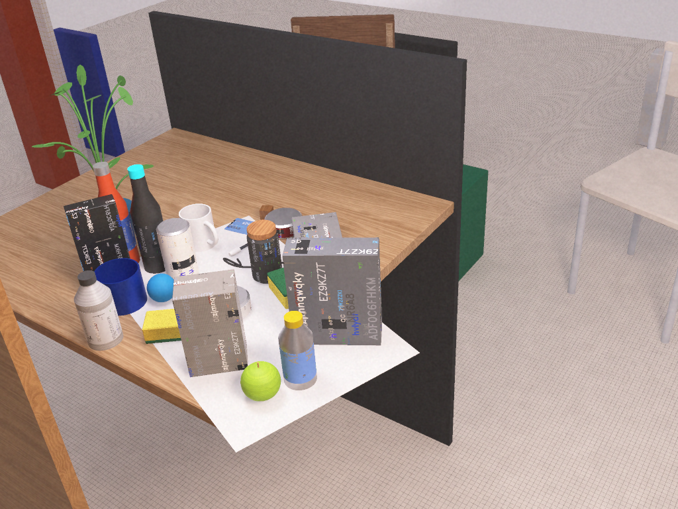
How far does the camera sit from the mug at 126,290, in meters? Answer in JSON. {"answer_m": 1.39}
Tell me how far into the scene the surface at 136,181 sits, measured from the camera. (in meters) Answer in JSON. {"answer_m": 1.42}
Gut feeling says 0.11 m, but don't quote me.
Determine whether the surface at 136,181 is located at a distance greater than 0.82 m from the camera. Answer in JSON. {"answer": true}
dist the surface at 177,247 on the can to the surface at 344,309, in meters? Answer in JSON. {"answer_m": 0.39}
